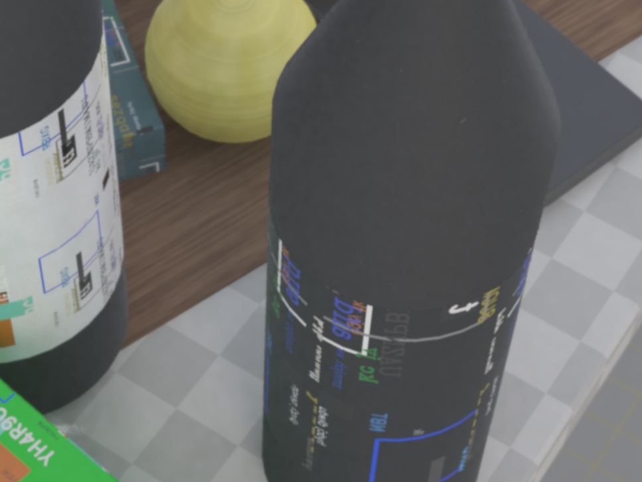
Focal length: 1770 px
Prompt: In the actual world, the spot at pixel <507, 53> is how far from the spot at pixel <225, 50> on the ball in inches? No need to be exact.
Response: 9 inches

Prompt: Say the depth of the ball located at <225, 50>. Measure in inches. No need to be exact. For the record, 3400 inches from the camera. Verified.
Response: Roughly 25 inches. The 3400 inches figure must have the wrong number or unit.

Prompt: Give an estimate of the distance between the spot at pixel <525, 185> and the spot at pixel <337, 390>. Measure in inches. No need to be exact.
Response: 4 inches

